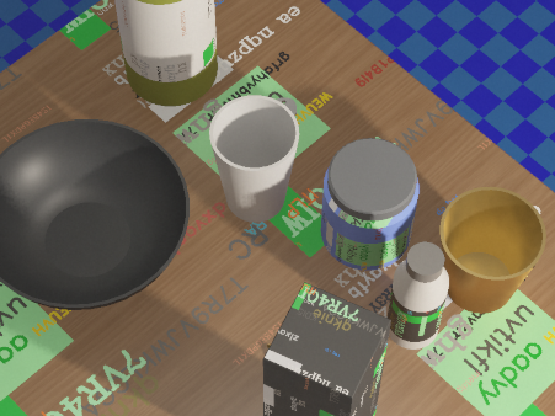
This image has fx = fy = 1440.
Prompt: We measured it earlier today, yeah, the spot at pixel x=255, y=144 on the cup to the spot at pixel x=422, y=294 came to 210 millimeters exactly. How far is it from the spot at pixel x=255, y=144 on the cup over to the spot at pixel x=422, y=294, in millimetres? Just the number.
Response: 210

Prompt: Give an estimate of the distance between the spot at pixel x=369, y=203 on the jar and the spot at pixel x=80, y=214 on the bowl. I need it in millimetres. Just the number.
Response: 253

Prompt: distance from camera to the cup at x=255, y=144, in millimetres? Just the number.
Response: 1185

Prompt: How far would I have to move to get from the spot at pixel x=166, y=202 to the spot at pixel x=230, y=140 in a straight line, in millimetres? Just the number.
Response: 73

